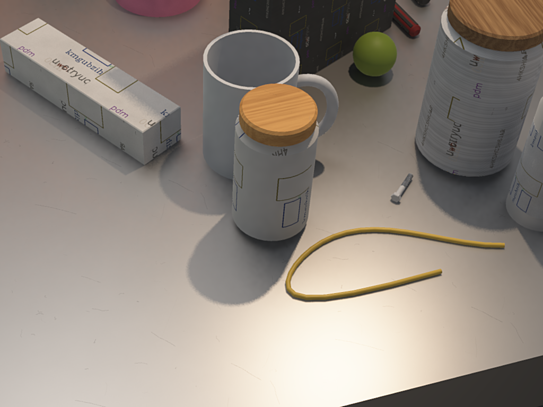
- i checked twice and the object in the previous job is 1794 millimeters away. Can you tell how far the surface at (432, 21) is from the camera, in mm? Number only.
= 1010
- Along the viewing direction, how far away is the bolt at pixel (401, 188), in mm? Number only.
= 827
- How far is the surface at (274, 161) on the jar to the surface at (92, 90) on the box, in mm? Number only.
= 216
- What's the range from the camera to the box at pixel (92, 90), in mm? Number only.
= 843
